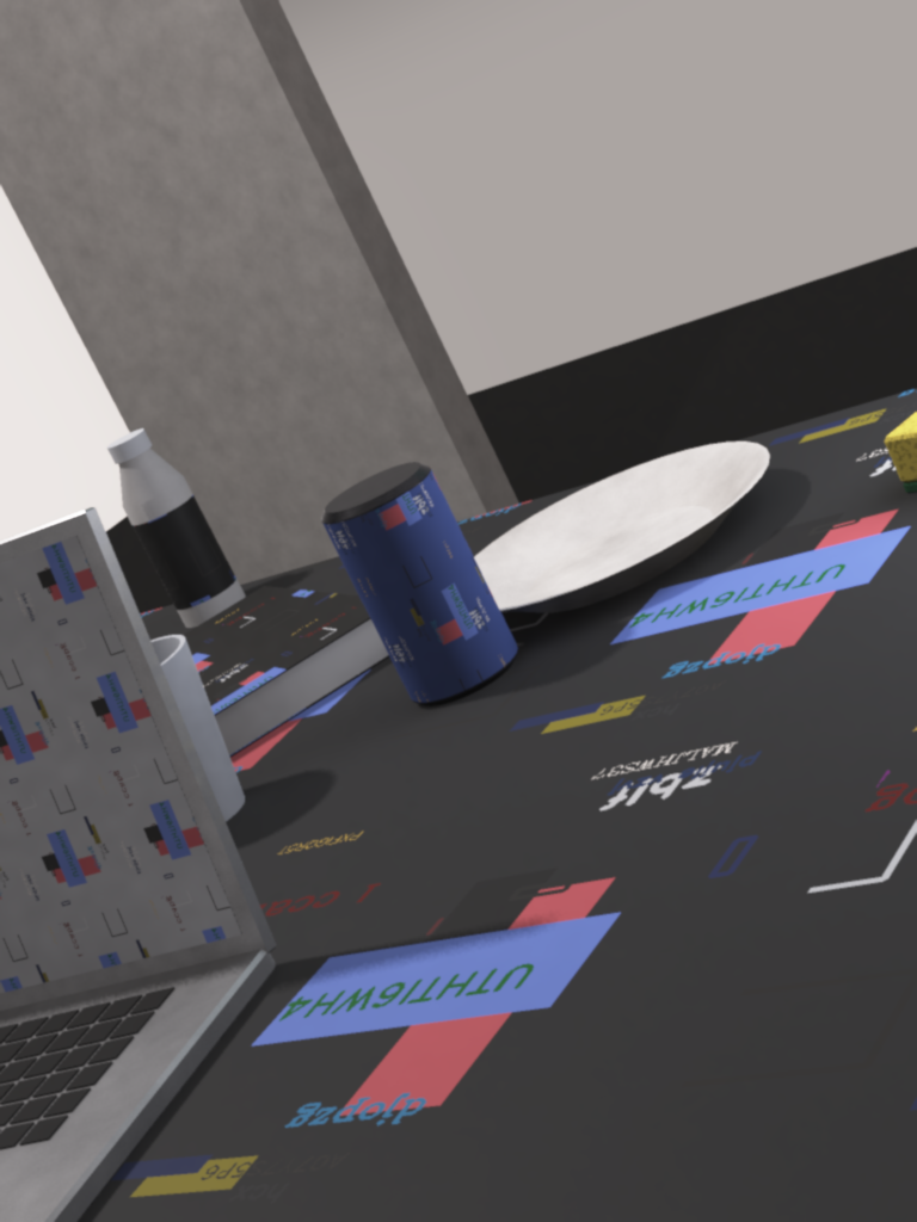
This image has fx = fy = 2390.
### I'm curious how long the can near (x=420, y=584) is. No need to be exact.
approx. 13 centimetres

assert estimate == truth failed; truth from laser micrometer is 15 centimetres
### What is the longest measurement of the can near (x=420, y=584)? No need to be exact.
15 centimetres

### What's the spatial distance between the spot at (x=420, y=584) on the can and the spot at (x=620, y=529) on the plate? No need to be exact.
approx. 24 centimetres

